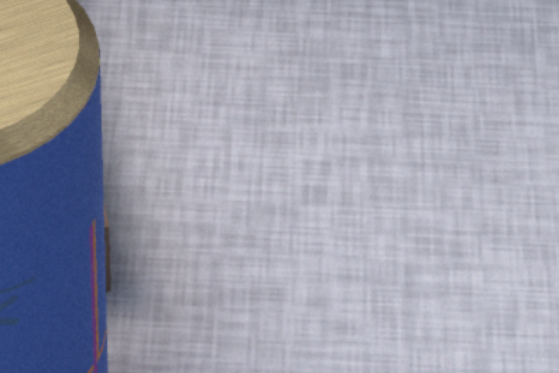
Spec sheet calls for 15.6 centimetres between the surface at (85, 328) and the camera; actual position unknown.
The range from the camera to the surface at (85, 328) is 53.1 centimetres.
